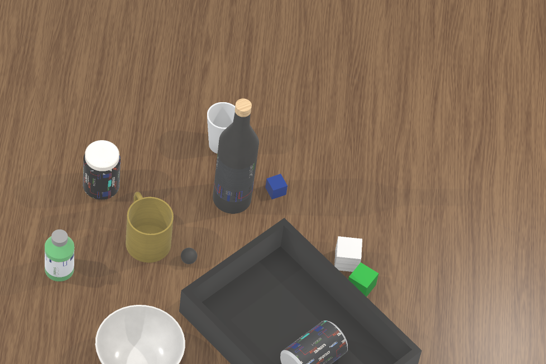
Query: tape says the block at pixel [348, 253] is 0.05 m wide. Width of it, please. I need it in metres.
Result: 0.05 m.
